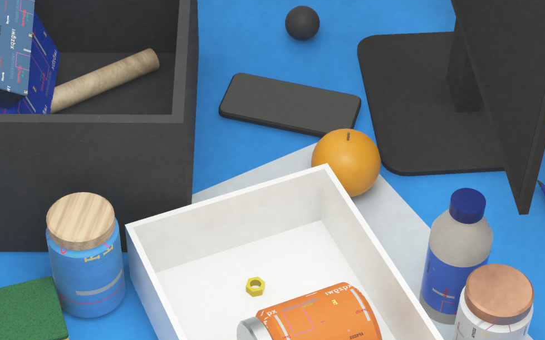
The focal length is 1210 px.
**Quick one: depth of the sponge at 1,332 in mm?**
1044

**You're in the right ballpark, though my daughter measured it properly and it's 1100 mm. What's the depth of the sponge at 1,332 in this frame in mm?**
1100

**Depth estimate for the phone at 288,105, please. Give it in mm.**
1358

